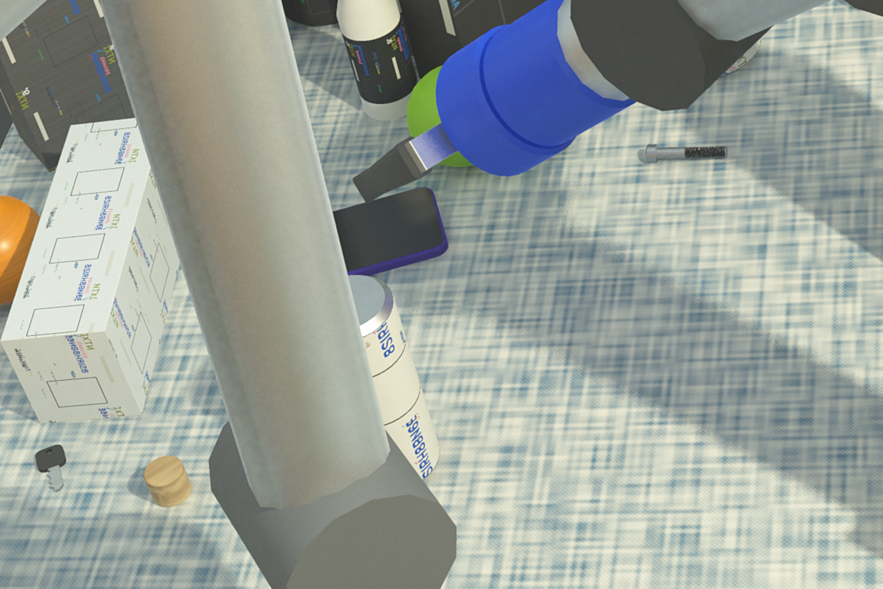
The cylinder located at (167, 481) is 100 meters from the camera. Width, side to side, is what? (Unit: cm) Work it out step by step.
100 meters can't be right, so I'll go by the picture.
Distance from the camera ~ 127.6 cm
Endpoints: (149, 489), (186, 473)
Size in pixels = sqrt((186 - 149)**2 + (489 - 473)**2) = 40 px
Focal length ~ 2130 px
Real size = distance from the camera * size in pixels / focal length = 127.6 * 40 / 2130 = 2.4 cm
